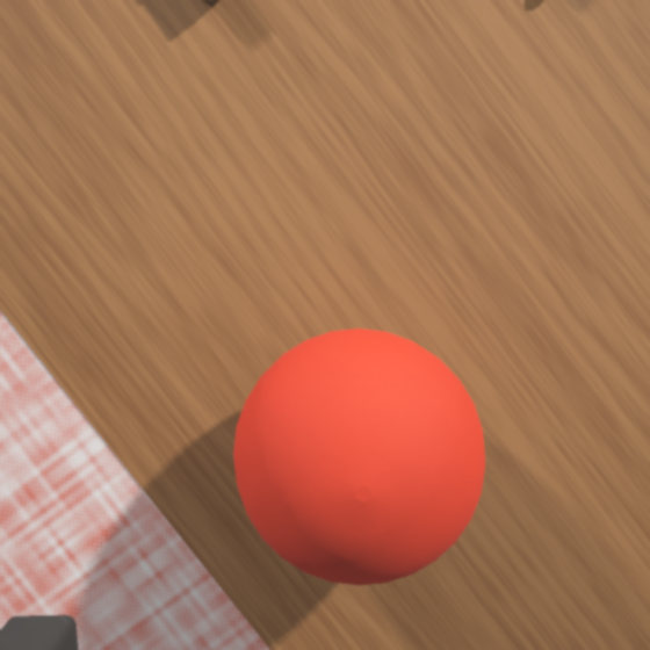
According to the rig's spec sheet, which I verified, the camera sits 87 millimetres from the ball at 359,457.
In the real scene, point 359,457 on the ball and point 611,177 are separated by 84 millimetres, point to point.
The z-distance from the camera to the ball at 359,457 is 87 millimetres.
